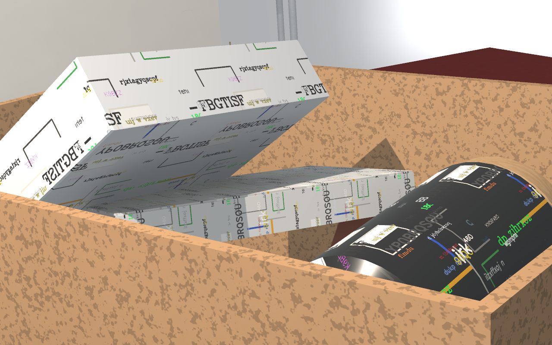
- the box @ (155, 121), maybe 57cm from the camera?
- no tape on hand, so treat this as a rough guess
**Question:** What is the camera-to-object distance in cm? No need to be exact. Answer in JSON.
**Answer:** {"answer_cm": 46}

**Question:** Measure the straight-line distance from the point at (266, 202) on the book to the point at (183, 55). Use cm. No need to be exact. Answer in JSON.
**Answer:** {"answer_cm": 9}

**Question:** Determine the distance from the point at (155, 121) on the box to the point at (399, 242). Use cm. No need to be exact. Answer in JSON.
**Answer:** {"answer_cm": 13}

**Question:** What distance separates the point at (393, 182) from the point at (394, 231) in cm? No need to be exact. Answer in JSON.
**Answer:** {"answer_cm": 14}

